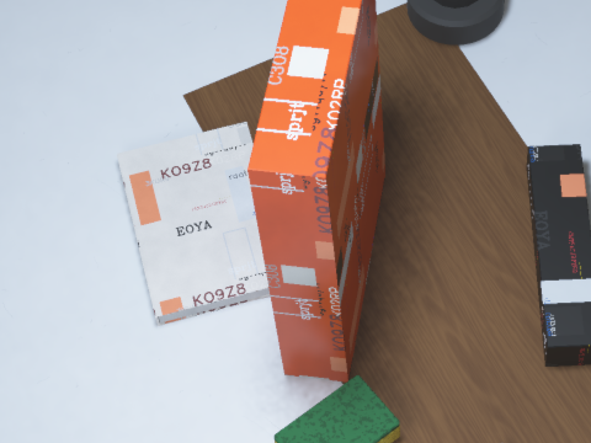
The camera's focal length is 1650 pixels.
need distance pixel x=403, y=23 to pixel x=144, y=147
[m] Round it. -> Roughly 0.3 m in a straight line.
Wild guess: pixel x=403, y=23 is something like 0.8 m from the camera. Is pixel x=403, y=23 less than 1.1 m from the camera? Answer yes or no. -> no
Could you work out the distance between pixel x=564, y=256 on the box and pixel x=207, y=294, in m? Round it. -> They're about 0.3 m apart.
